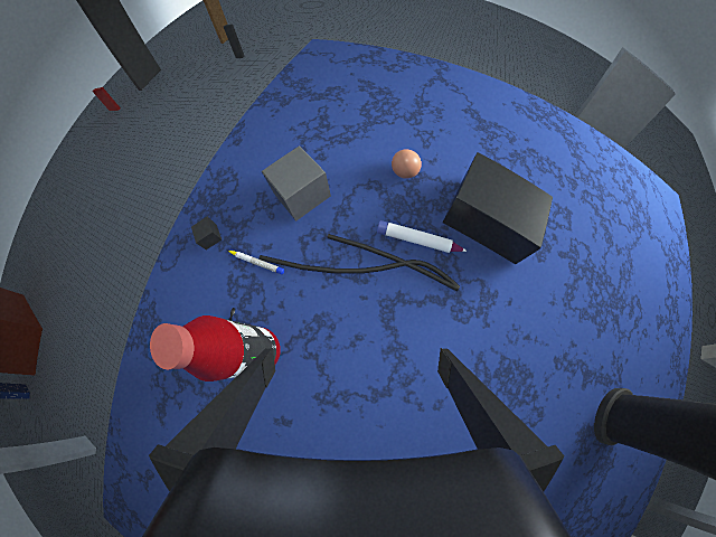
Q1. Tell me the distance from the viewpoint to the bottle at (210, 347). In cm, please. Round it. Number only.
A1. 17

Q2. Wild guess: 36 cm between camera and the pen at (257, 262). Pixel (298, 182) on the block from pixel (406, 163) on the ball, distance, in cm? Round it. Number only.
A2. 14

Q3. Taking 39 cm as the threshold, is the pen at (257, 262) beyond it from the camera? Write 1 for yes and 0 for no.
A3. 0

